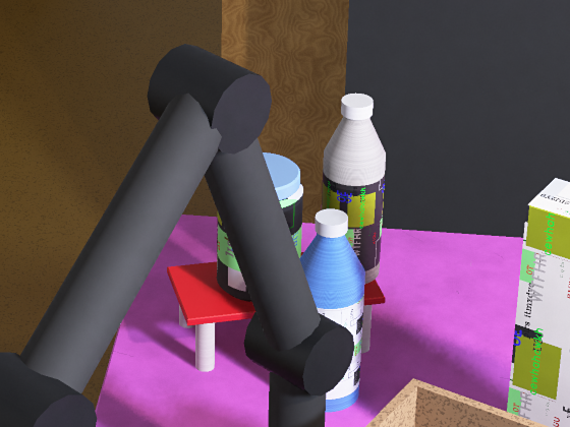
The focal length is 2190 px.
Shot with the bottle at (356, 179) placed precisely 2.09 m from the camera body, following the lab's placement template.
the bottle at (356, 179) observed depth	2.09 m
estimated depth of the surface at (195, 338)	2.12 m
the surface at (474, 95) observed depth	2.89 m
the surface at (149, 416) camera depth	2.06 m
